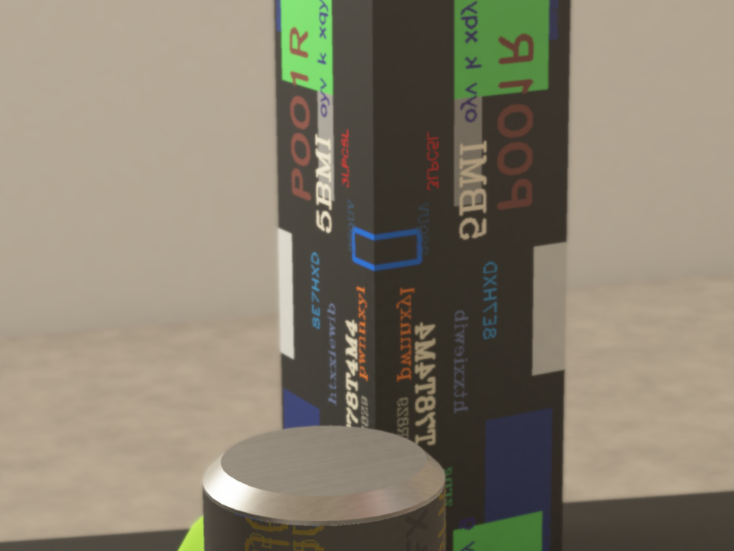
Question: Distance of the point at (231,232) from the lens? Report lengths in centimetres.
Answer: 344.8

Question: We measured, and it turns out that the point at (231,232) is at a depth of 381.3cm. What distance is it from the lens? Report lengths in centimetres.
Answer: 381.3

